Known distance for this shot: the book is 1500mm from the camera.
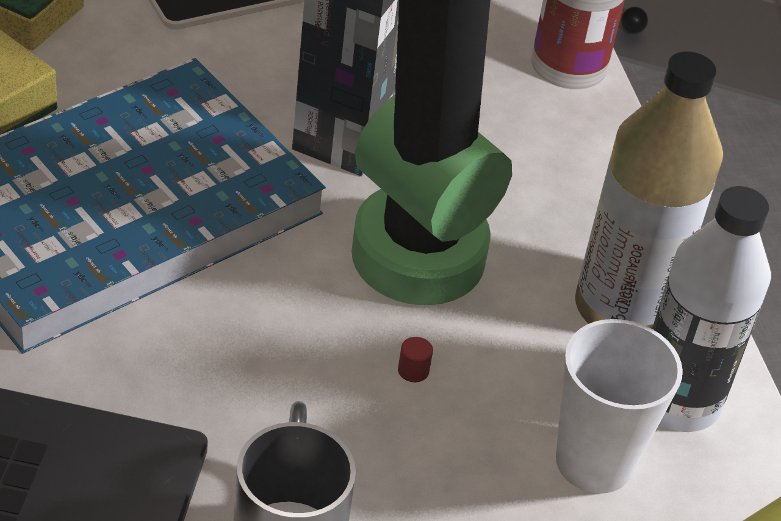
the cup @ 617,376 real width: 79mm
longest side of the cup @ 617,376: 137mm
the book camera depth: 1500mm
